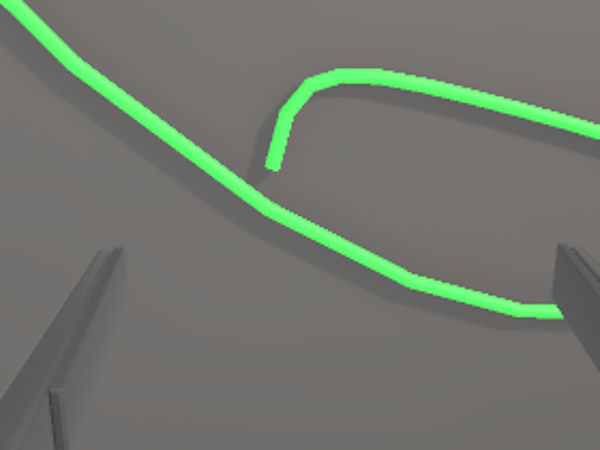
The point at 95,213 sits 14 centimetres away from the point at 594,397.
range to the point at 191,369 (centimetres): 19.4
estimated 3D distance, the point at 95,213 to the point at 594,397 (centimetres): 14
